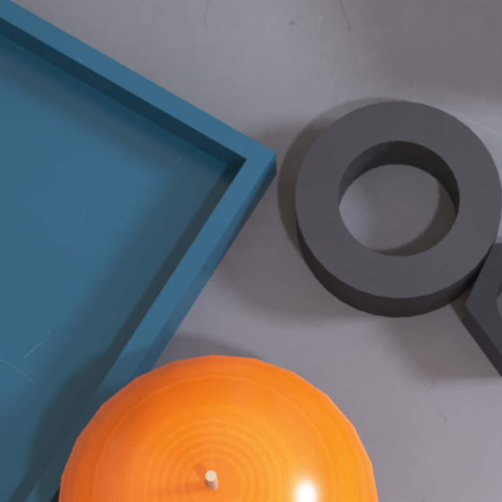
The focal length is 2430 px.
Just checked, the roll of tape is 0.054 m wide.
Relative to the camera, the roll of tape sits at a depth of 0.647 m.
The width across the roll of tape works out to 0.054 m.
